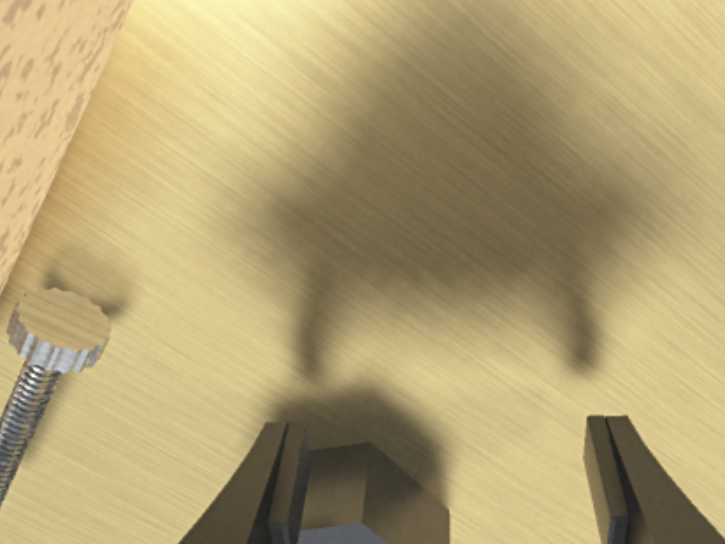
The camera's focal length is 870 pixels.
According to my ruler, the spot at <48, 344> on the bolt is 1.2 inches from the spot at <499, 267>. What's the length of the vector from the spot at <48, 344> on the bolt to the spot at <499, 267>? 1.2 inches, as you mentioned.
